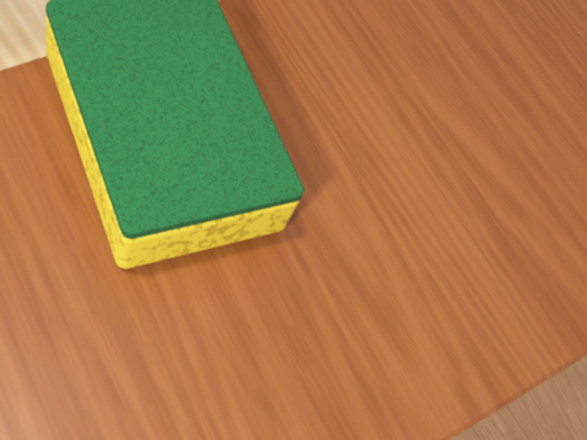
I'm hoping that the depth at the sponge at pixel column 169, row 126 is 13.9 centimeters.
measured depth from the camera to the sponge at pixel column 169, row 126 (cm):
28.5
